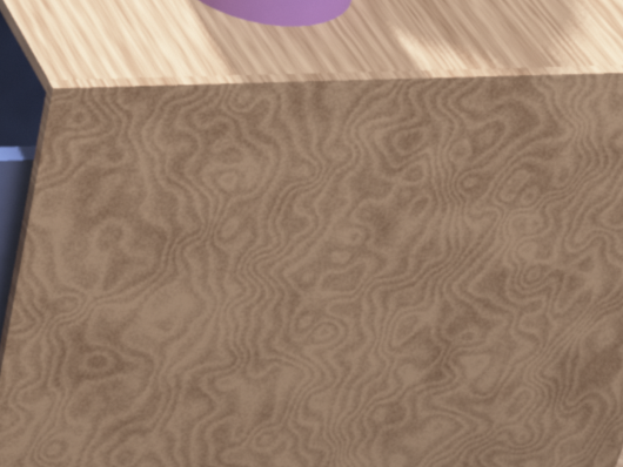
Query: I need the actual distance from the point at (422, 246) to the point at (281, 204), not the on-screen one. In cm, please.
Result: approximately 6.6 cm
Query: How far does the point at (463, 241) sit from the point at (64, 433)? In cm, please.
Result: approximately 16.4 cm
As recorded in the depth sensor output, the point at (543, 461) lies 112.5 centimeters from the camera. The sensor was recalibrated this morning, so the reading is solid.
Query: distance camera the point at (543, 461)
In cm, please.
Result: 112.5 cm
